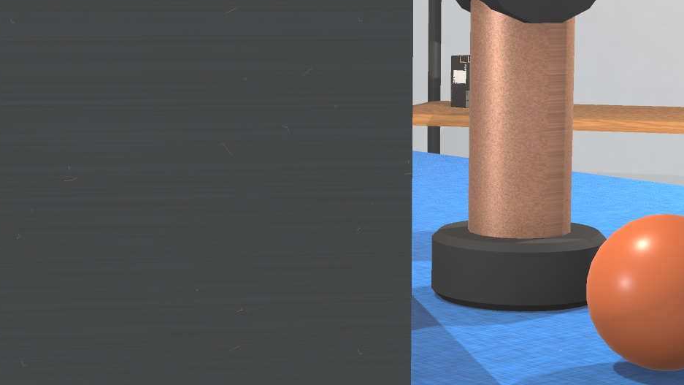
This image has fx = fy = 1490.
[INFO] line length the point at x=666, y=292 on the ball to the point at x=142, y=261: 0.244 m
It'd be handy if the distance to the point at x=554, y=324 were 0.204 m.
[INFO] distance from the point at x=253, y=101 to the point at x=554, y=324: 0.316 m
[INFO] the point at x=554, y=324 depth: 0.728 m
